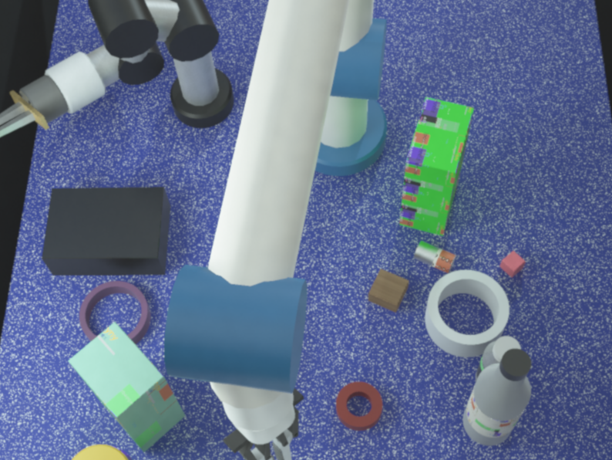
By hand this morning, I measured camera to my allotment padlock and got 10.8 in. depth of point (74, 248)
50.3 in
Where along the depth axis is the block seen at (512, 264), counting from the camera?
50.6 in
